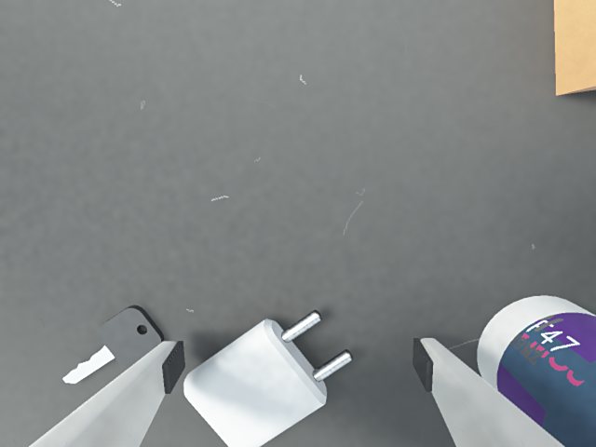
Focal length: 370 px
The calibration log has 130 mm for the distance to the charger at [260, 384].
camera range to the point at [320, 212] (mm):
133
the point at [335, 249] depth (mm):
135
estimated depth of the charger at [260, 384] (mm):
130
